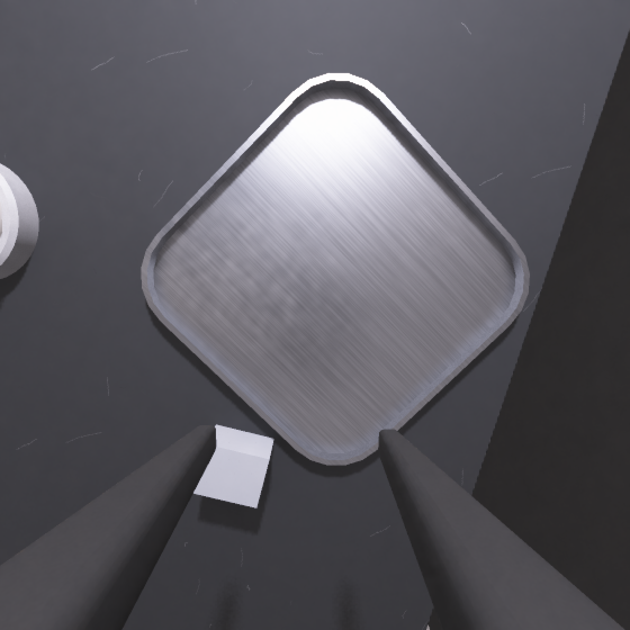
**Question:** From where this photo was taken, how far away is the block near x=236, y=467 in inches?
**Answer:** About 9.1 in.

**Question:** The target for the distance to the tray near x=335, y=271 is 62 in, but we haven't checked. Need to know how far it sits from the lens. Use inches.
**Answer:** About 9.7 in.

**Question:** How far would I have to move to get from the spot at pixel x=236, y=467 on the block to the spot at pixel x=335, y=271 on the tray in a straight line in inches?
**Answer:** About 6.1 in.

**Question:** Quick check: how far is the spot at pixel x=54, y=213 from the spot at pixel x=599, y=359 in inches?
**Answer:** About 31 in.

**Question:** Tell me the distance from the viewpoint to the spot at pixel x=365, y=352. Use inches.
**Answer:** About 10 in.

